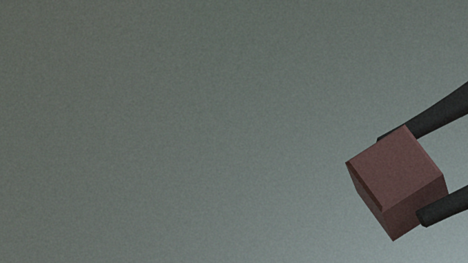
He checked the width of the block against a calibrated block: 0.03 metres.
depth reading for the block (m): 0.51
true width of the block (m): 0.03
